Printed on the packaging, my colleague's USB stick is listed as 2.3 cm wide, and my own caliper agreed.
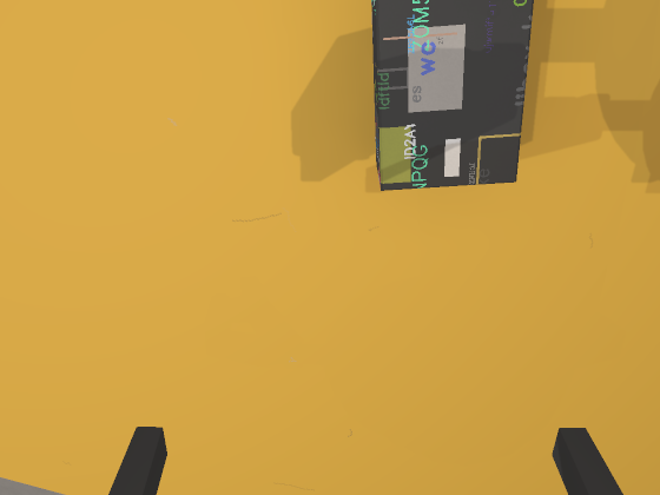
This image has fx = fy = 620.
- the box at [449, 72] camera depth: 20.3 cm
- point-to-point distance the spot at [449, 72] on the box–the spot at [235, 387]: 18.7 cm
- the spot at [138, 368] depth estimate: 30.3 cm
